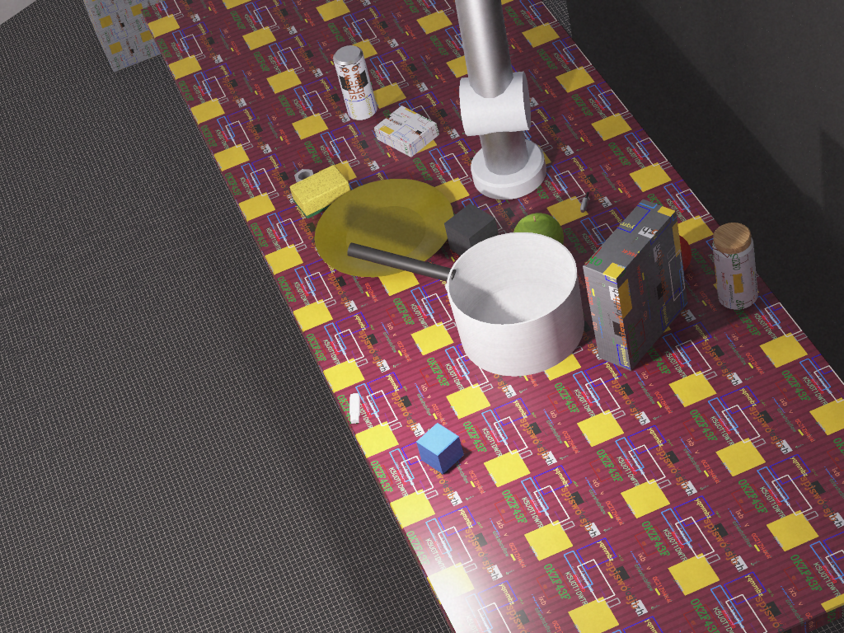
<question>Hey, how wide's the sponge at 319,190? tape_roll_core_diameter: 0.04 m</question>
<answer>0.06 m</answer>
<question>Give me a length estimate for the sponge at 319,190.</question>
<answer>0.09 m</answer>
